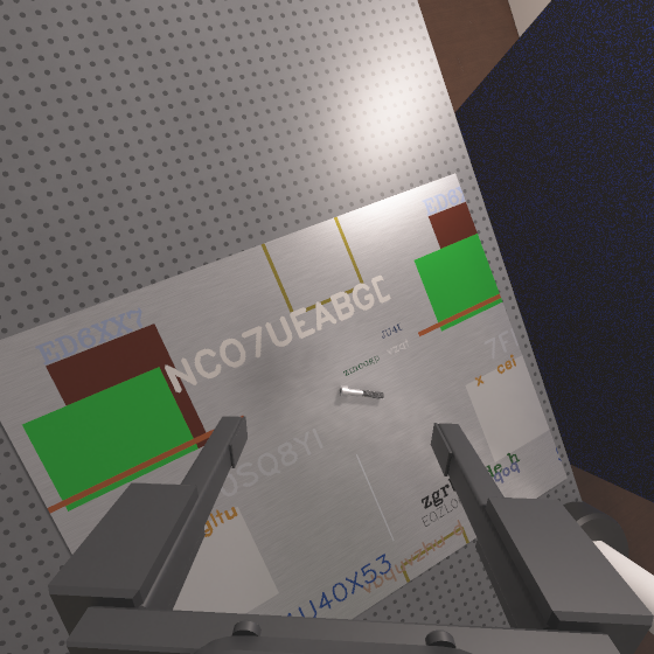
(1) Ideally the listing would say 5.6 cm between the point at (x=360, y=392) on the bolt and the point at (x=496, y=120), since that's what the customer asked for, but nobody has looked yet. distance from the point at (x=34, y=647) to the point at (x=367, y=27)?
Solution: Roughly 56.8 cm.
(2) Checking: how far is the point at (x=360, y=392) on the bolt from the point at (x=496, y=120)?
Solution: Straight line: 64.7 cm.
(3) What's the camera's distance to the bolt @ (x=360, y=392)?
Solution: Depth: 24.4 cm.
